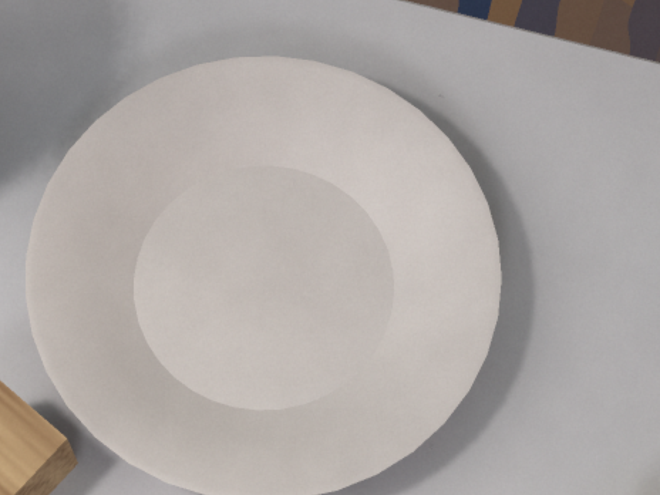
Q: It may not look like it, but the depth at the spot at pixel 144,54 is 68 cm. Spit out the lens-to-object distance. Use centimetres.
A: 68 cm.
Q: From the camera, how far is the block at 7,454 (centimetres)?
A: 58.1 cm.
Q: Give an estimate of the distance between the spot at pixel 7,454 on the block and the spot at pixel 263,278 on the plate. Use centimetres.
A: 12.2 cm.
